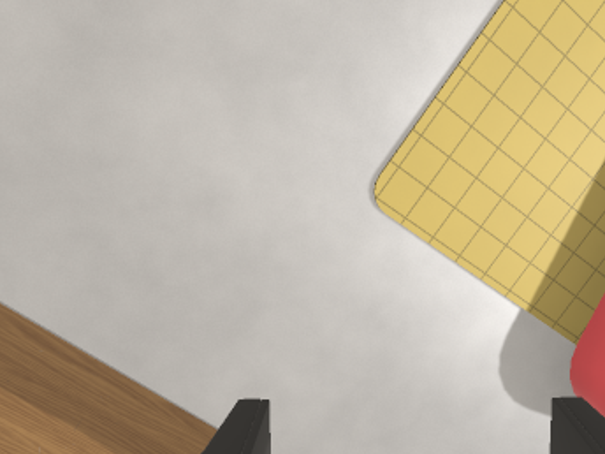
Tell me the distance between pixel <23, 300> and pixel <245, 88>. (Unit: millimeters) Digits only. 129
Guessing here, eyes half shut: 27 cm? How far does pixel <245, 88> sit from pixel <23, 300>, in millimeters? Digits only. 129
